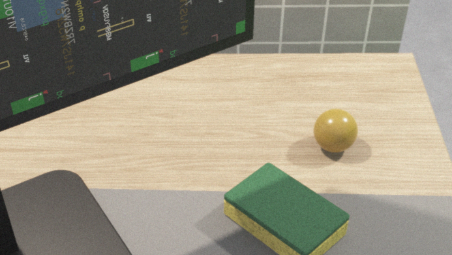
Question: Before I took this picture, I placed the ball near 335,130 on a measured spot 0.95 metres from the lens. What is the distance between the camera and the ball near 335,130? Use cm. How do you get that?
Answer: Depth = 95.0 cm (as stated)
So the depth is 95.0 cm.
